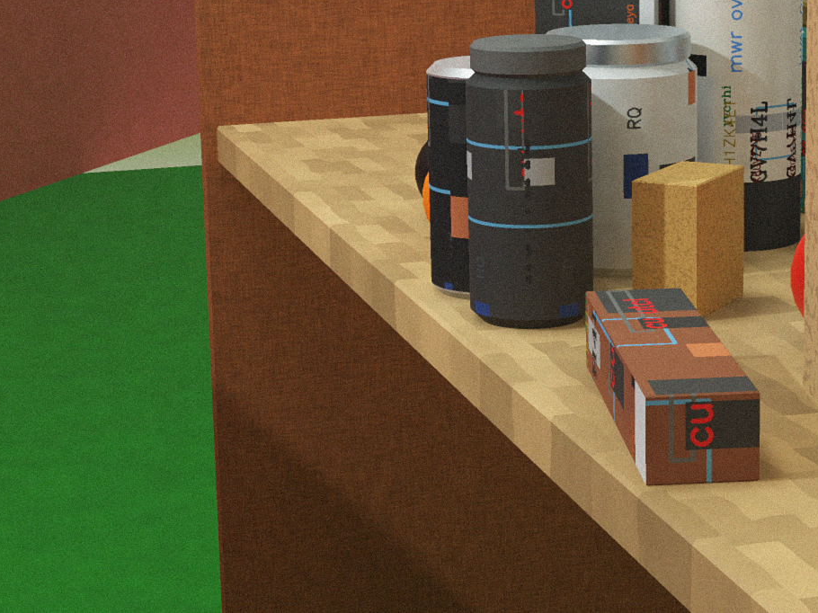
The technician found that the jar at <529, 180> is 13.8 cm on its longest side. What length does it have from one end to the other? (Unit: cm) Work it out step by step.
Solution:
Physical size = 13.8 cm (from the question)
Answer: 13.8 cm
